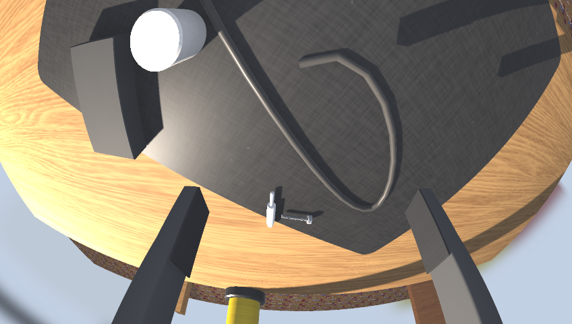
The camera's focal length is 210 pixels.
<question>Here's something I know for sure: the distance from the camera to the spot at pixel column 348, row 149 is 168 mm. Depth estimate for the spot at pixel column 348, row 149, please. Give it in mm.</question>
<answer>168</answer>
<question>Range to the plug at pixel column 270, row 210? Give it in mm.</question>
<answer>202</answer>
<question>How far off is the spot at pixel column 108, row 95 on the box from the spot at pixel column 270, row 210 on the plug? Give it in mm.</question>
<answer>178</answer>
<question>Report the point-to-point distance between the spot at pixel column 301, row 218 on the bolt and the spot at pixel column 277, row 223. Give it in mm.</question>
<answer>34</answer>
